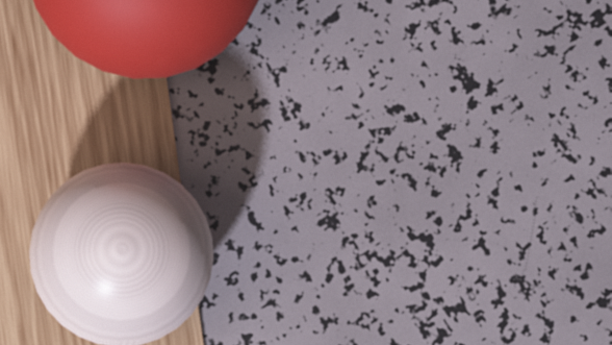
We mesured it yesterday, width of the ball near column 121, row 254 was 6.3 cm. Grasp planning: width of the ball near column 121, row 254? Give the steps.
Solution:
Real size = 6.3 cm, as given
There's nothing to calculate: the width is 6.3 cm.
